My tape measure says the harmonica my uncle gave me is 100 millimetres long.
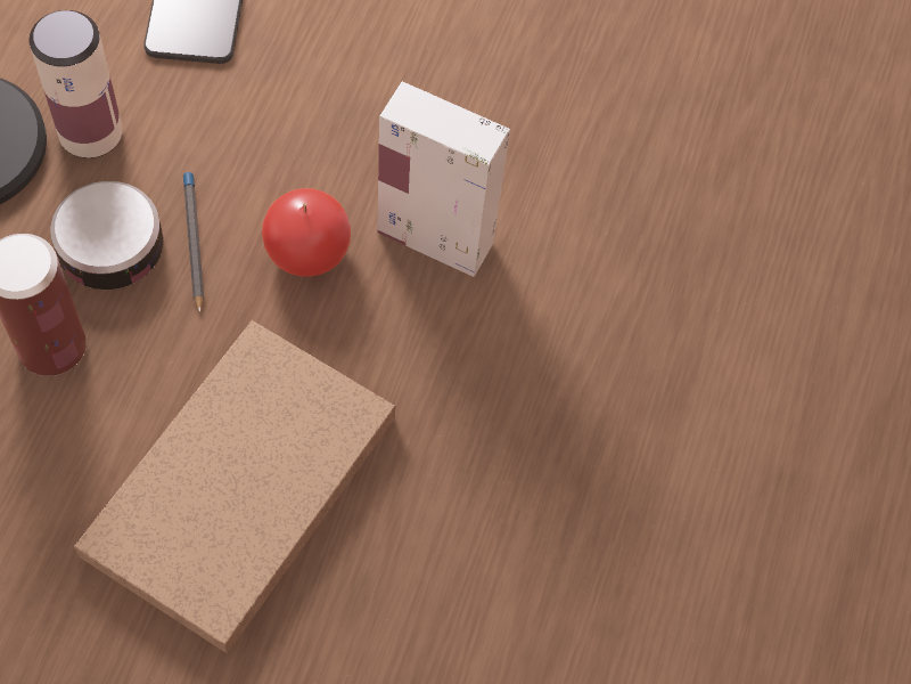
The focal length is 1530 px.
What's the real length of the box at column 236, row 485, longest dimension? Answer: 221 millimetres
